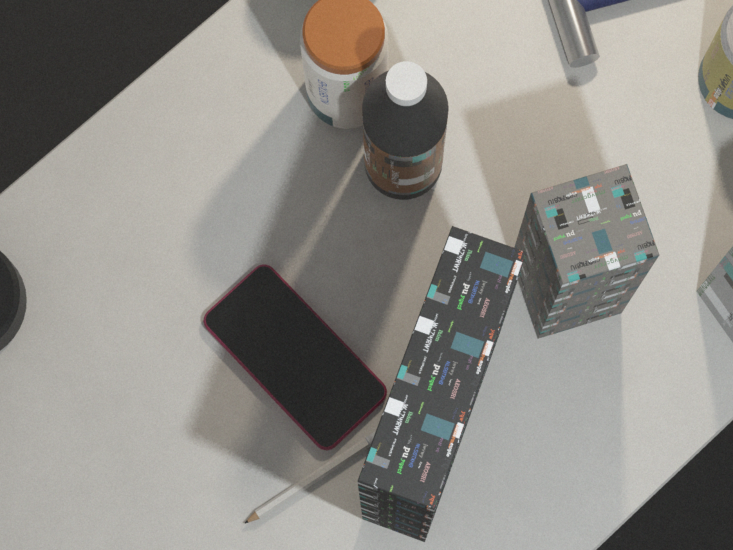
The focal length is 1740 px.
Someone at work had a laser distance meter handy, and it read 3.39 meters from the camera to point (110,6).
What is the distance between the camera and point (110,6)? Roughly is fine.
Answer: 3.39 meters
